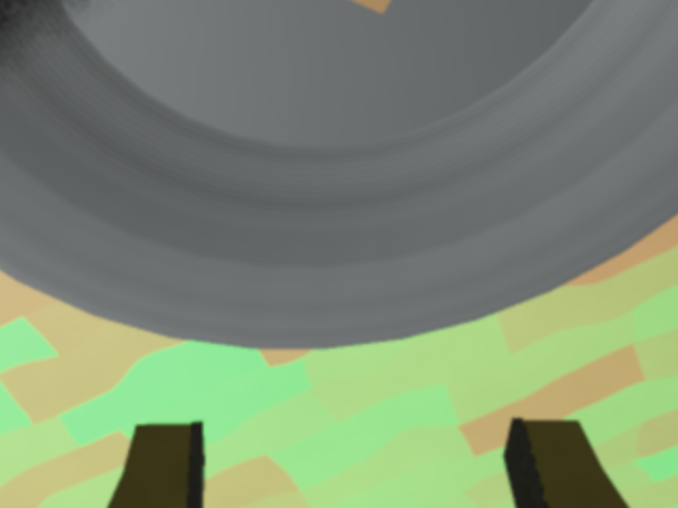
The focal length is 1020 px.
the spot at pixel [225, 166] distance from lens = 251 mm
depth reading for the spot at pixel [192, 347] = 294 mm
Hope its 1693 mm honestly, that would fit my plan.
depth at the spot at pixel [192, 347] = 294 mm
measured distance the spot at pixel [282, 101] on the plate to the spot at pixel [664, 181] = 97 mm
